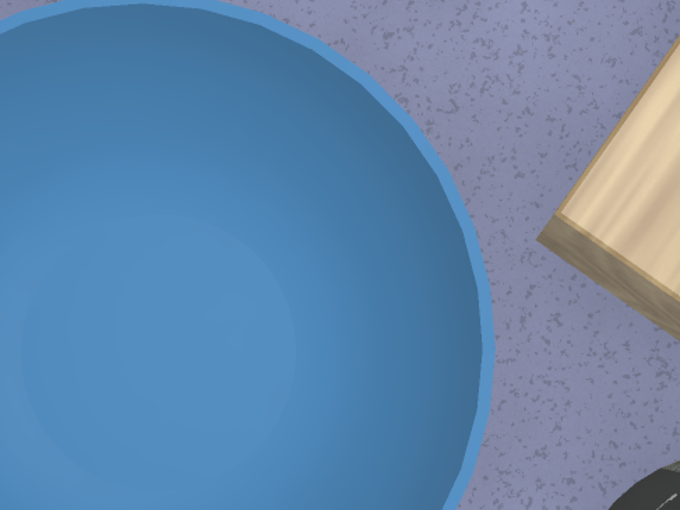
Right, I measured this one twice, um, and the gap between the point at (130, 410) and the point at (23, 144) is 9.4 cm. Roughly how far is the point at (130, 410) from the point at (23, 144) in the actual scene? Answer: The answer is 9.4 cm.
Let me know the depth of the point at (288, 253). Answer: 69.8 cm from the camera.
